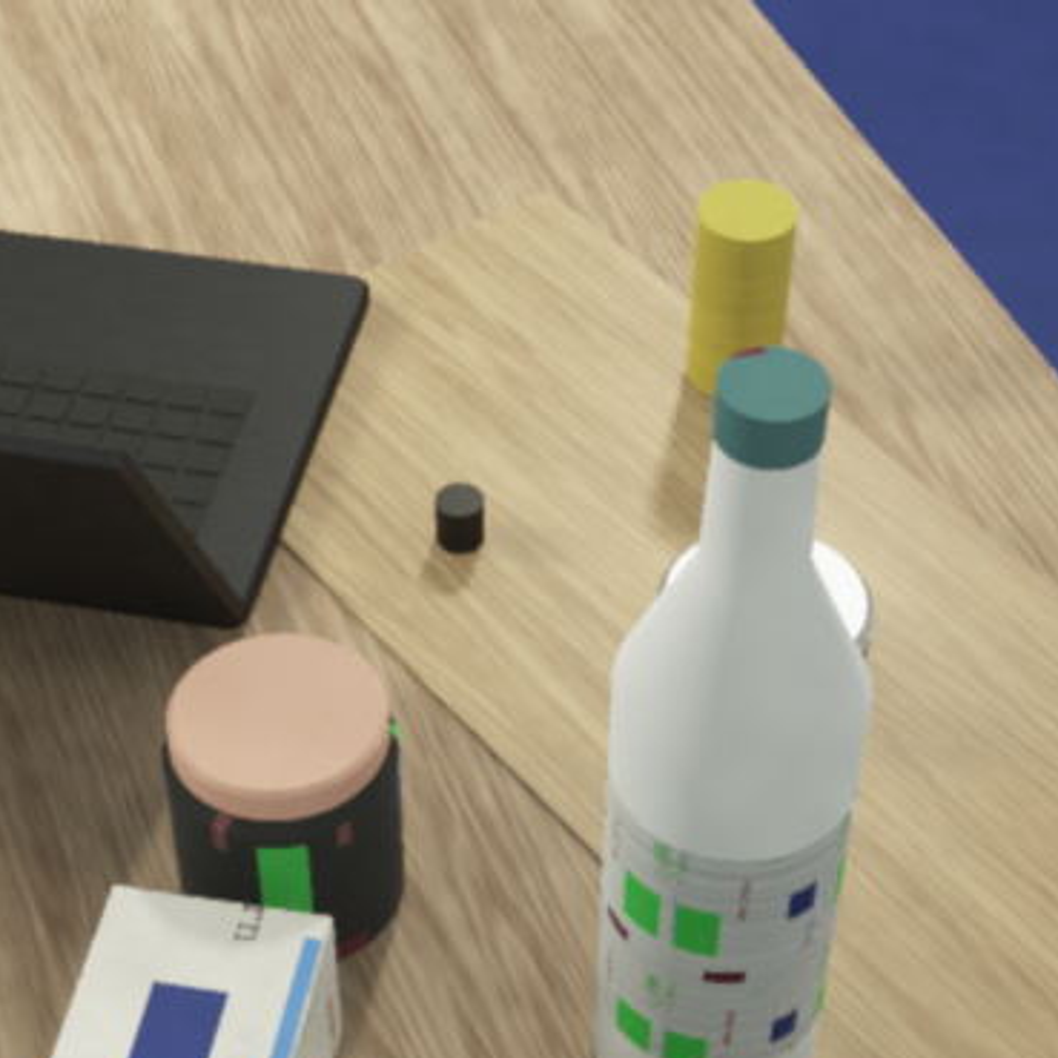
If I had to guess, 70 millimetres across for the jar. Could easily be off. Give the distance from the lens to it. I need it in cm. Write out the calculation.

Real size ~ 7.8 cm
Edge pixels: (169, 802), (398, 793)
Size in the image = sqrt((398 - 169)**2 + (802 - 793)**2) = 229 px
Focal length ~ 2510 px
Depth = focal length * real size / size in the image = 2510 * 7.8 / 229 = 85.5 cm
